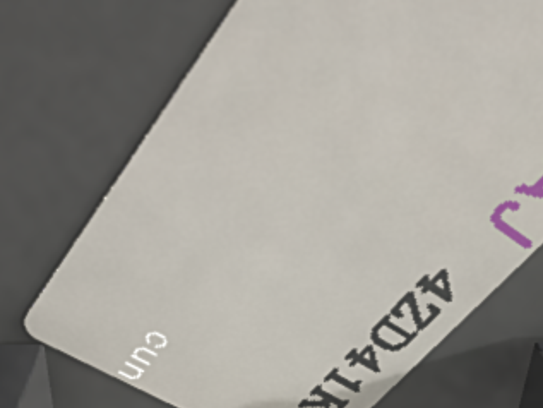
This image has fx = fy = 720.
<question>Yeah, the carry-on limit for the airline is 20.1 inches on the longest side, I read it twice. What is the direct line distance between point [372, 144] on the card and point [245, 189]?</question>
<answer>0.7 inches</answer>
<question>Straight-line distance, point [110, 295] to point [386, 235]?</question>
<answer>1.6 inches</answer>
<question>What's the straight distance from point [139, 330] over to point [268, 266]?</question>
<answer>0.9 inches</answer>
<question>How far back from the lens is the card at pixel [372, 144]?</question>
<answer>3.7 inches</answer>
